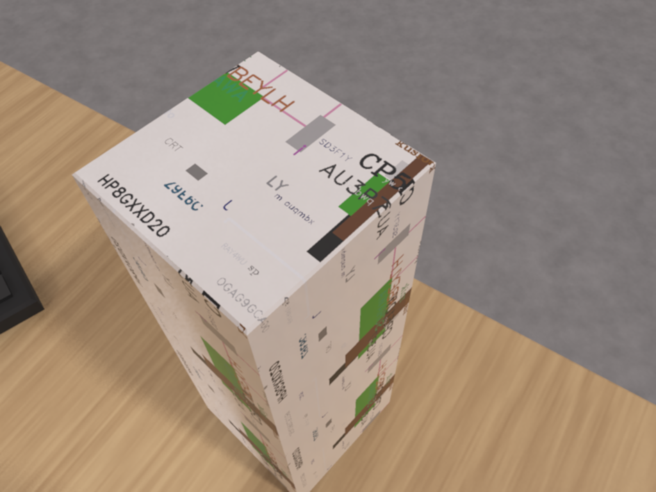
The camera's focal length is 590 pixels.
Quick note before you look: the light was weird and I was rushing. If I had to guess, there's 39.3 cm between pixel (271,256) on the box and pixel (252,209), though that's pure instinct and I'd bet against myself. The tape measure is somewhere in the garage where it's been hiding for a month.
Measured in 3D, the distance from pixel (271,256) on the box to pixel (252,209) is 1.5 cm.
